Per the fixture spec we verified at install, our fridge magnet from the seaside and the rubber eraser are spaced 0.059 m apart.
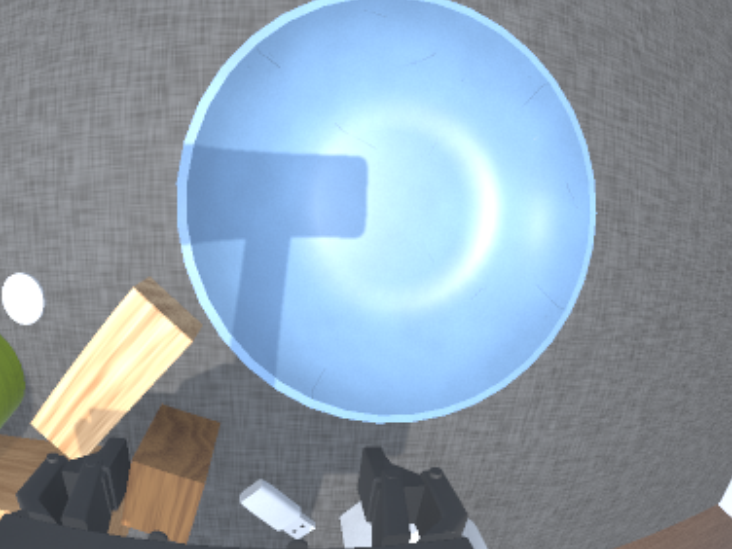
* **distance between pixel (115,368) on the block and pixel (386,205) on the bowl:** 0.114 m
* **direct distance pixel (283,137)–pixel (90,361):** 0.105 m
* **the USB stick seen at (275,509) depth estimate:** 0.161 m
